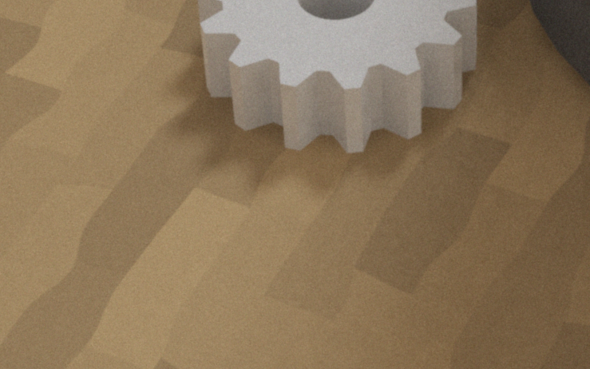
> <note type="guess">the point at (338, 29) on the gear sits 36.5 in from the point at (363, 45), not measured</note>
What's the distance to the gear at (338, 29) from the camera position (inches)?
16.2 in.
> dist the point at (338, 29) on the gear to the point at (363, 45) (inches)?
0.3 in.
